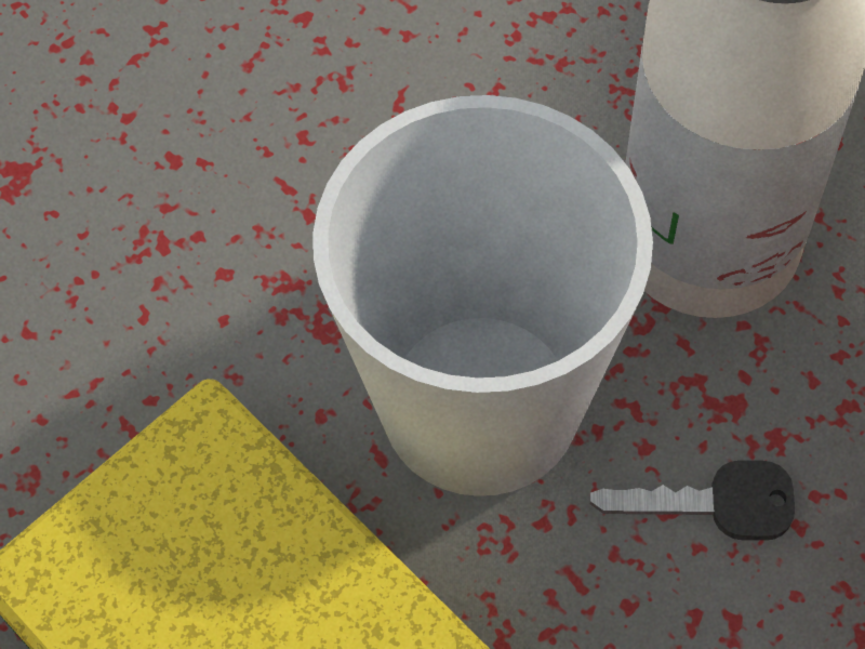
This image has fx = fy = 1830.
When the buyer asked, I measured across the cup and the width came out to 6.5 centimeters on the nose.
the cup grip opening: 6.5 centimeters
